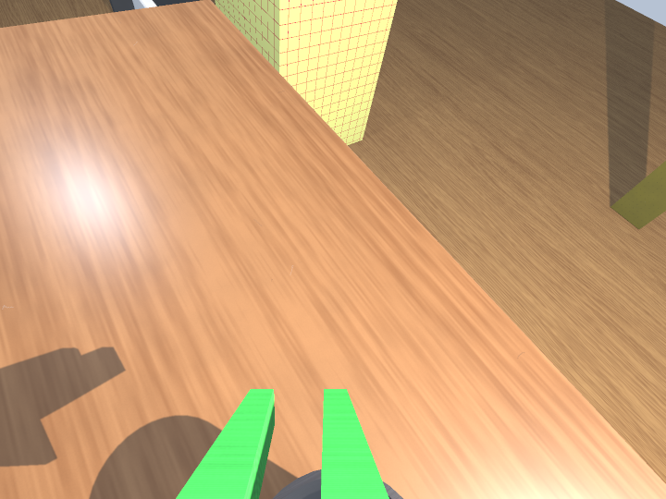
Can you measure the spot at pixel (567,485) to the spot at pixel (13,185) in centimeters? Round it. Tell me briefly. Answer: Straight-line distance, the spot at pixel (567,485) to the spot at pixel (13,185): 47 centimetres.
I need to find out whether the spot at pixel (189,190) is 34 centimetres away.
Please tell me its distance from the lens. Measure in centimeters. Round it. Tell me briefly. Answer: The spot at pixel (189,190) sits 32 centimetres from the camera.
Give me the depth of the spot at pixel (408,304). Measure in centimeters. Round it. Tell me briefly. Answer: The distance from the camera to the spot at pixel (408,304) is 29 centimetres.
